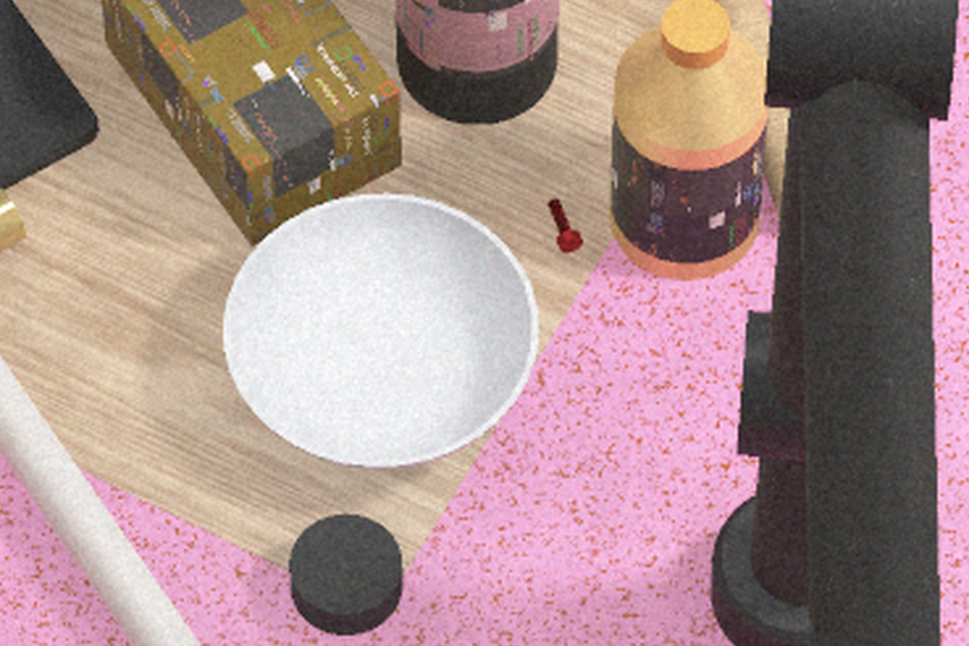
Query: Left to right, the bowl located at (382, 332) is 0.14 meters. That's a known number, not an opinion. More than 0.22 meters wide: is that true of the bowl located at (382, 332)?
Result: No.
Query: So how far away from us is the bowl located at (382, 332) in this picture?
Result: 2.47 meters.
